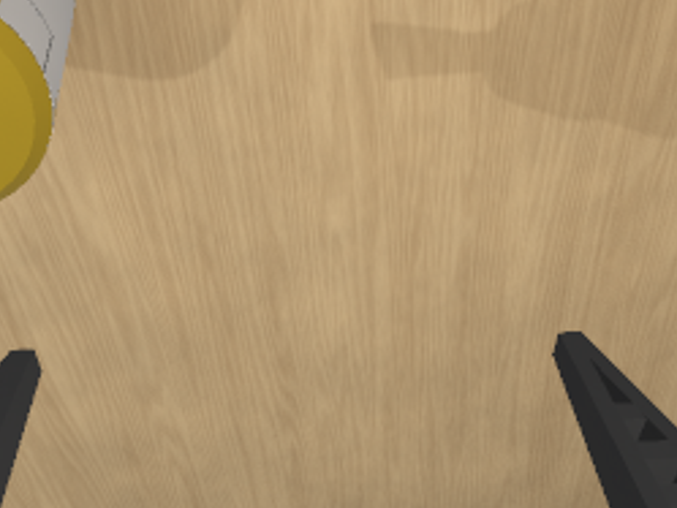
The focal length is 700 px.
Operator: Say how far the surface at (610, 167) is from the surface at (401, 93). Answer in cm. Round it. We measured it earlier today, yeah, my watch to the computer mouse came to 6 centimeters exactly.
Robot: approx. 14 centimeters
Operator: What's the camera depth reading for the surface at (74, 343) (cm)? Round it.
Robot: approx. 38 centimeters
